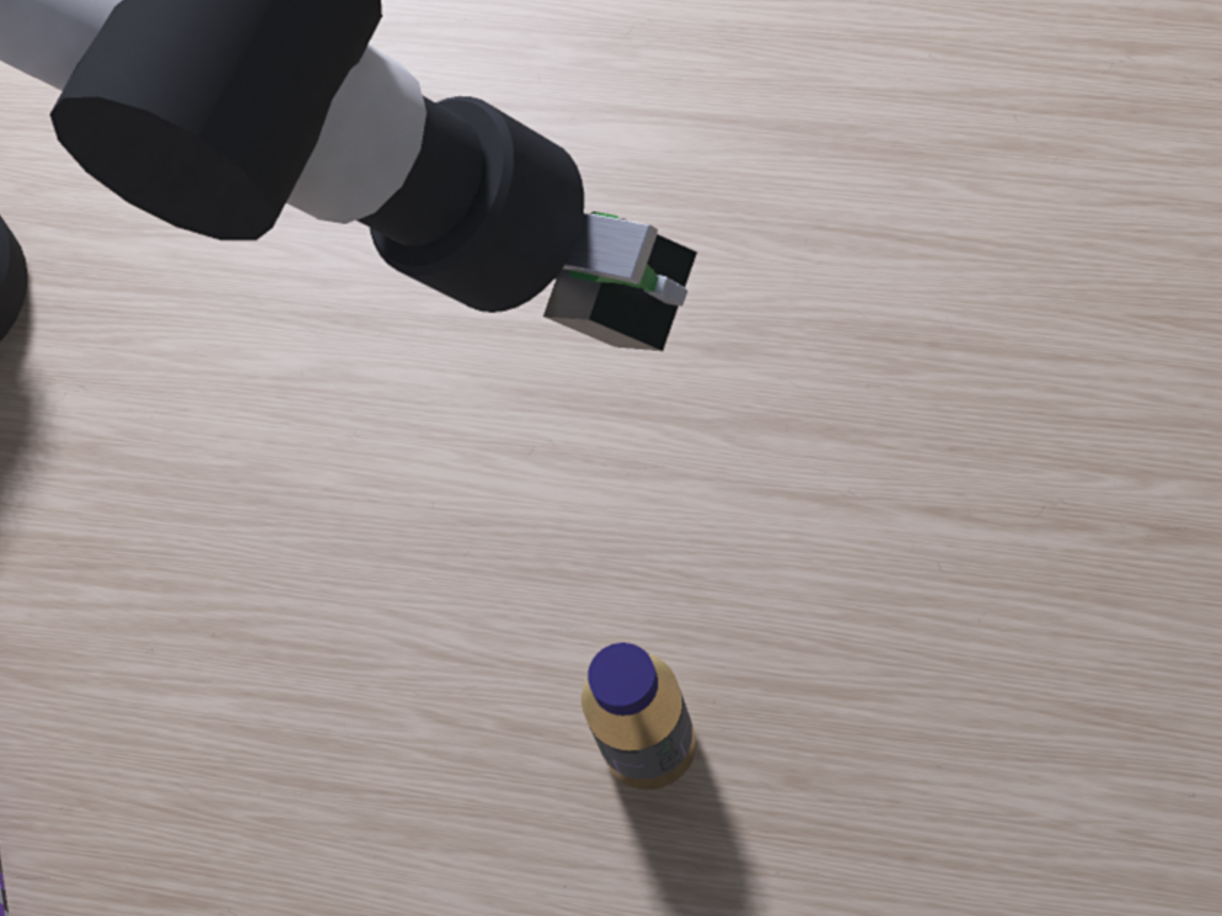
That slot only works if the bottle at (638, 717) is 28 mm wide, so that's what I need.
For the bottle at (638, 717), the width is 43 mm.
